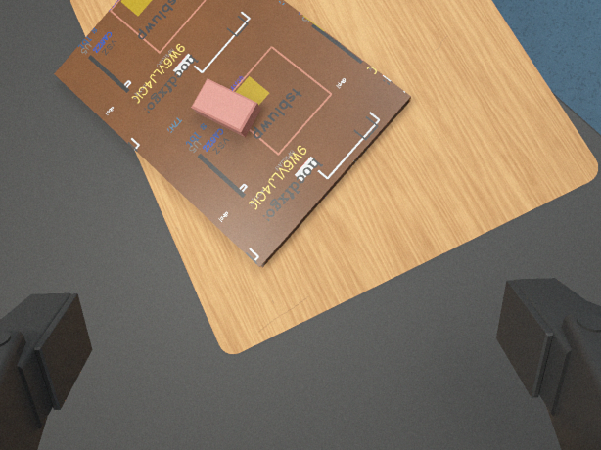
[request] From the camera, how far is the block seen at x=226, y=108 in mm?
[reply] 353 mm
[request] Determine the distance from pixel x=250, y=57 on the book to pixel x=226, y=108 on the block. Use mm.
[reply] 49 mm
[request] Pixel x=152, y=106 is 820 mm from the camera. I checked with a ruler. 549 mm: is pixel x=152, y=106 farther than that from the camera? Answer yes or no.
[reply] yes
